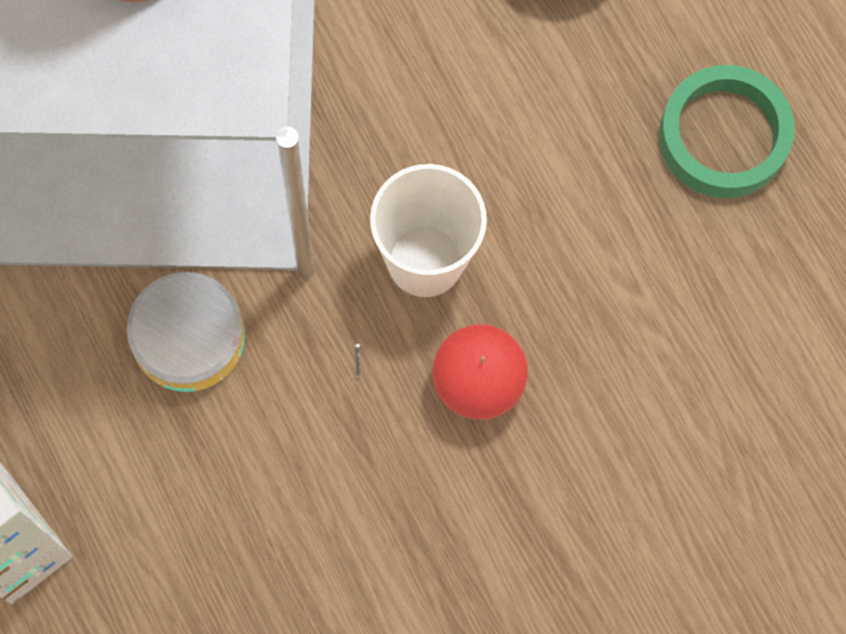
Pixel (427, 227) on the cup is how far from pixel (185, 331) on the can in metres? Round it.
Straight line: 0.2 meters.
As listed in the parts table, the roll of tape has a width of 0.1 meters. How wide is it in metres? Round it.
0.1 meters
